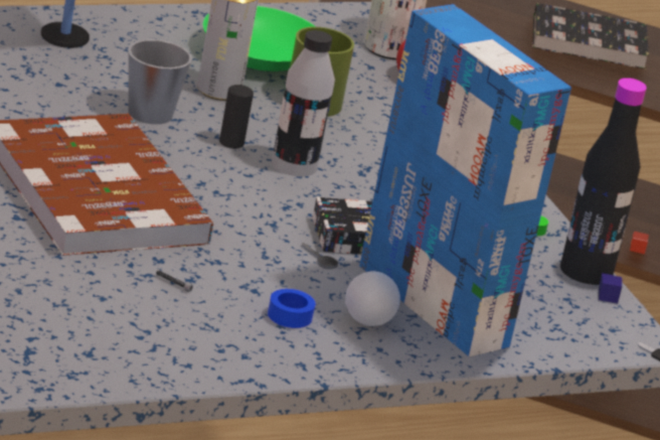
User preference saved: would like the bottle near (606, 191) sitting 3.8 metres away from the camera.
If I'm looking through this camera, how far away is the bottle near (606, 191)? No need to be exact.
3.3 metres
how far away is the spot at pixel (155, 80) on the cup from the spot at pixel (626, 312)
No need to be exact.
0.6 metres
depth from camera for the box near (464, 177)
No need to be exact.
3.1 metres
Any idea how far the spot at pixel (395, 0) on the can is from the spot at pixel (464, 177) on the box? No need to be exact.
0.6 metres
